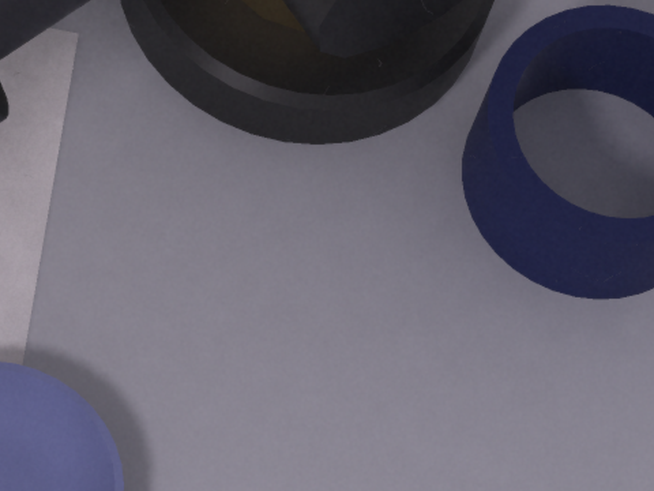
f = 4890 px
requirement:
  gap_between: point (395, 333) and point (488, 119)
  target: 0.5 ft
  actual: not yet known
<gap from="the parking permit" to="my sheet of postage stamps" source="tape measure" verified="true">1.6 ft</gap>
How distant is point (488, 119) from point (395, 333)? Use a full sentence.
Taking depth into account, point (395, 333) and point (488, 119) are 0.3 ft apart.
